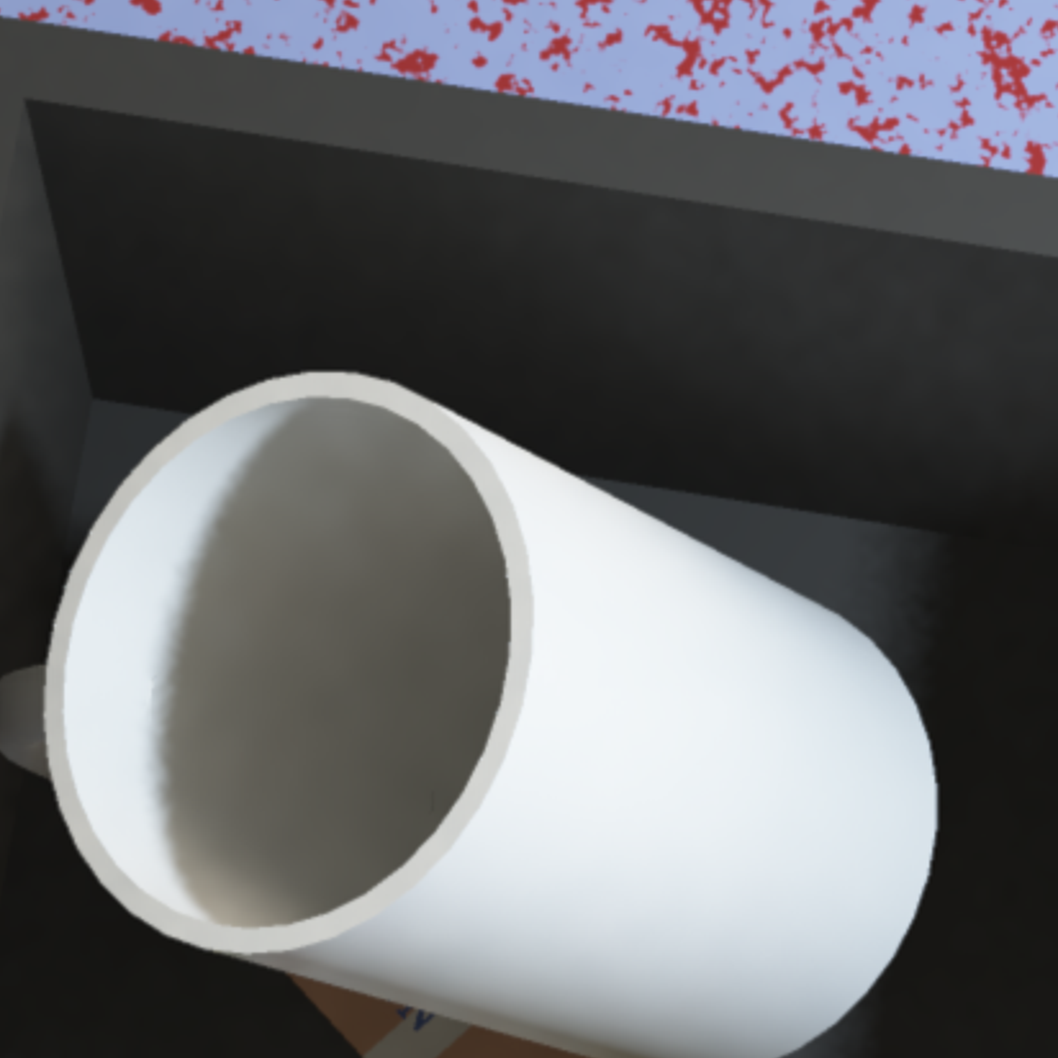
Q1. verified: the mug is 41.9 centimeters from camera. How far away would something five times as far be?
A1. 209.5 centimeters.

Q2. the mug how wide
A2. 5.5 centimeters.

